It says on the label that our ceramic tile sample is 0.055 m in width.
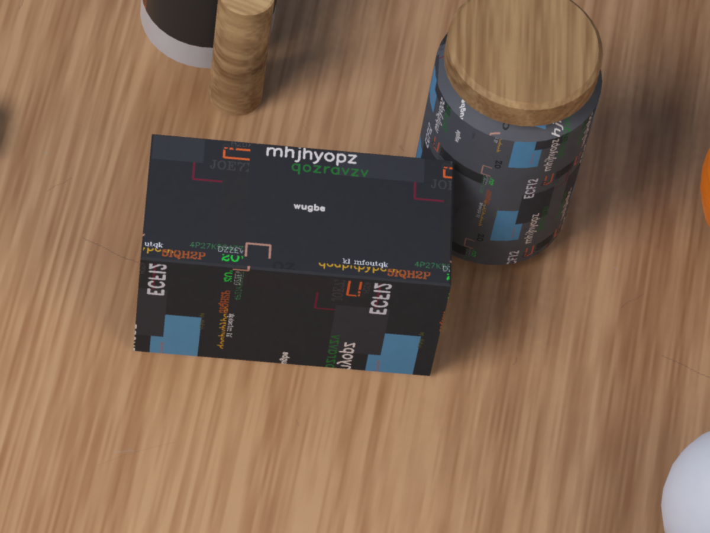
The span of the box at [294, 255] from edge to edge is 0.12 m.
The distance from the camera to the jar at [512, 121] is 1.21 m.
